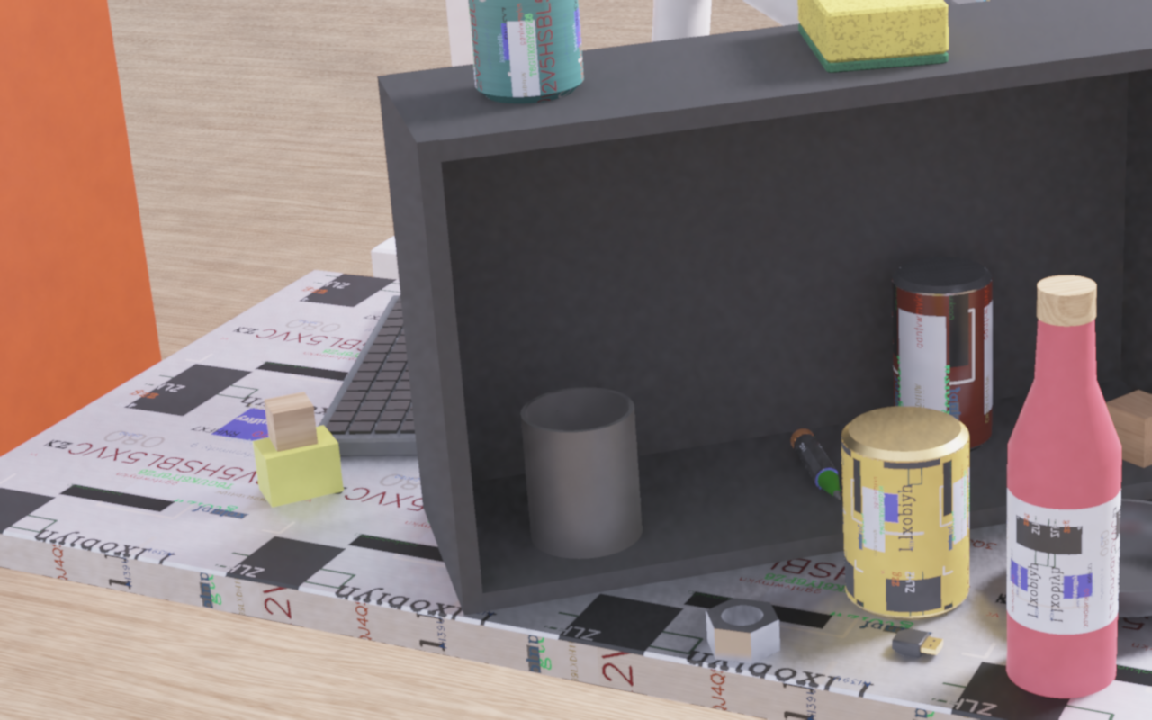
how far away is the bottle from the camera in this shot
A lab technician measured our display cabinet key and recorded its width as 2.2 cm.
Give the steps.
Real span ≈ 5.9 cm
Edges: (1007, 485), (1119, 488)
Span in the image = √((1119 − 1007)² + (488 − 485)²) = 112 px
Focal length ≈ 2170 px
Distance from the camera = focal length × real span ÷ span in the image = 2170 × 5.9 ÷ 112 = 114.3 cm
